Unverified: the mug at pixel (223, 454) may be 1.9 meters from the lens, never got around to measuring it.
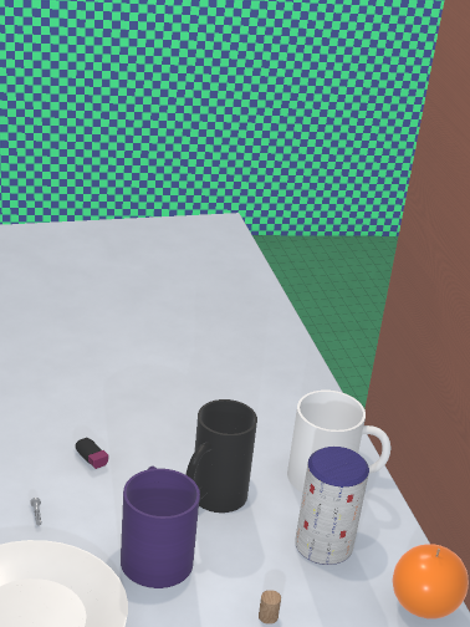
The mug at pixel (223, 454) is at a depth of 1.33 meters.
